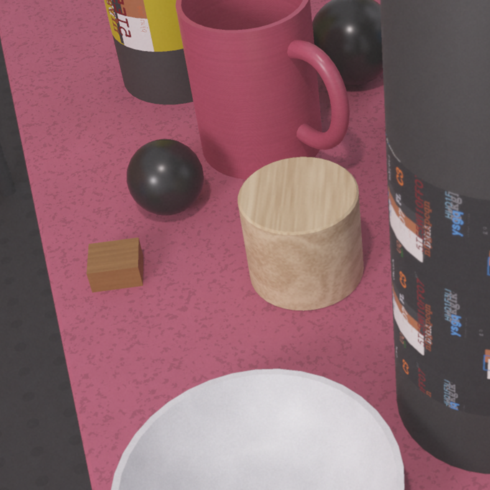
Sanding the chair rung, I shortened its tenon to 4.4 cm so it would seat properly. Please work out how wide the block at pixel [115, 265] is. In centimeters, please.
2.9cm
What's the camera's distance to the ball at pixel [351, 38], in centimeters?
64.8cm
